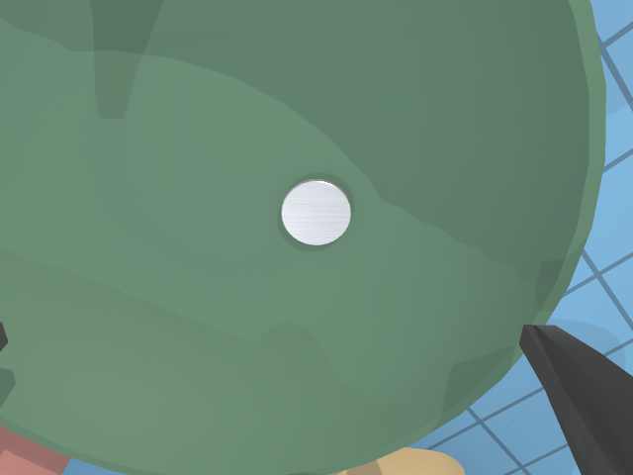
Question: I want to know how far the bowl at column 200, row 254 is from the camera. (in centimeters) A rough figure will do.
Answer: 15 cm

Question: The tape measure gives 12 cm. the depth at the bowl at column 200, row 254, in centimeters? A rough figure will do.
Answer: 12 cm

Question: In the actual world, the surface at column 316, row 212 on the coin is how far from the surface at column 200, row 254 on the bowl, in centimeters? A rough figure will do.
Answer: 3 cm

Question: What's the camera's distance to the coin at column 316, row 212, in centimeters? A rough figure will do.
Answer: 11 cm

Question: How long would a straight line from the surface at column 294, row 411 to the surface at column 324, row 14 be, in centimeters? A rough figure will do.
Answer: 9 cm

